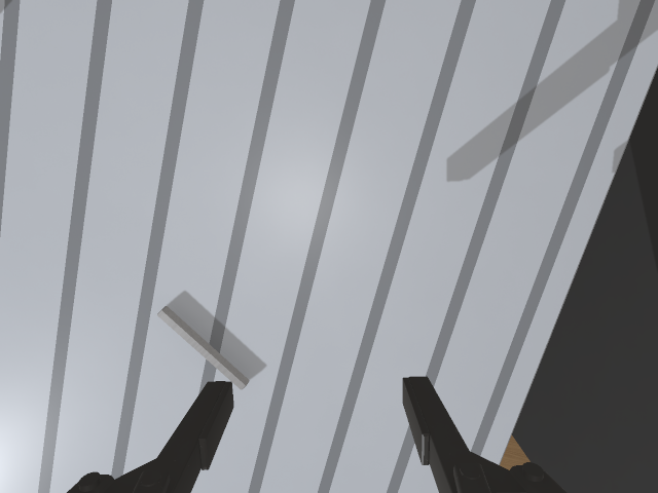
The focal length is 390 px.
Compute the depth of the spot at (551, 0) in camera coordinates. 171 millimeters
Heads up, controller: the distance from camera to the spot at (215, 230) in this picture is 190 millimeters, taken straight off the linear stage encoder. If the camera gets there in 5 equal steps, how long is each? 38 millimeters
